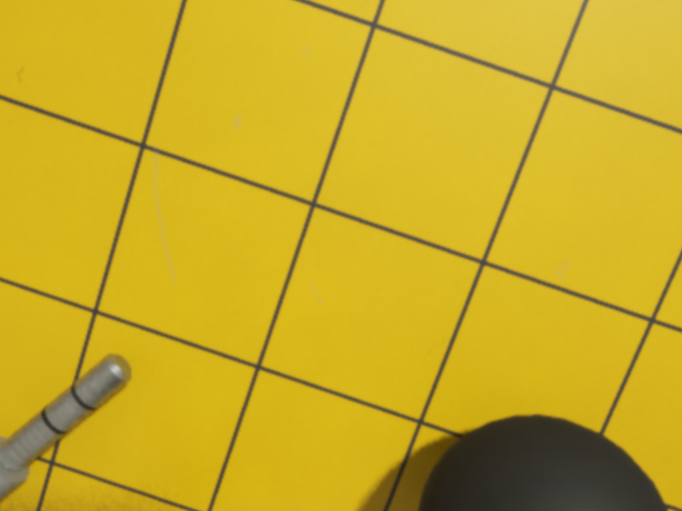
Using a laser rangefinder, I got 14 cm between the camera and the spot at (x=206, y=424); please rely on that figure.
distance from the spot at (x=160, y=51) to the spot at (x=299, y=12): 2.8 cm.
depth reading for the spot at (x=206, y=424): 14 cm.
